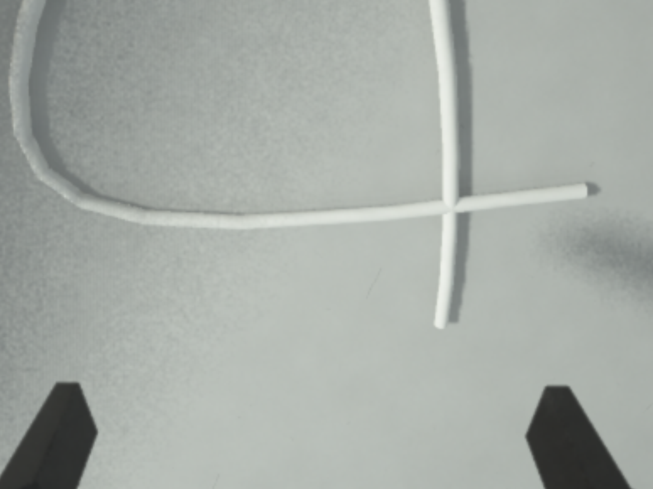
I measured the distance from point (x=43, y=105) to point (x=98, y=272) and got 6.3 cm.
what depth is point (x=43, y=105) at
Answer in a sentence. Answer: Seen from the camera, point (x=43, y=105) lies at a depth of 15.6 cm.
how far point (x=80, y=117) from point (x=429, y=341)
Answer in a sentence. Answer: The Euclidean distance from point (x=80, y=117) to point (x=429, y=341) measures 15.3 cm.
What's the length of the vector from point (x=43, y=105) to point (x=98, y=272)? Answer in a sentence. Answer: Going straight from point (x=43, y=105) to point (x=98, y=272) covers 6.3 cm.
